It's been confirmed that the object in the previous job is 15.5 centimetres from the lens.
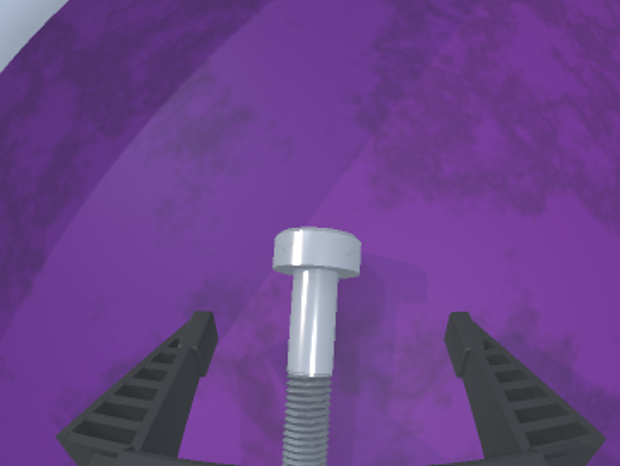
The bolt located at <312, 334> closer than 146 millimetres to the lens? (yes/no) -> yes
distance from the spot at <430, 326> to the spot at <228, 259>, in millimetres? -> ~84 millimetres
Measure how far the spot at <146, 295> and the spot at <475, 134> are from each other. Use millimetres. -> ~161 millimetres
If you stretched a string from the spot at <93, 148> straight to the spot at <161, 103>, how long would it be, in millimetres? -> ~41 millimetres
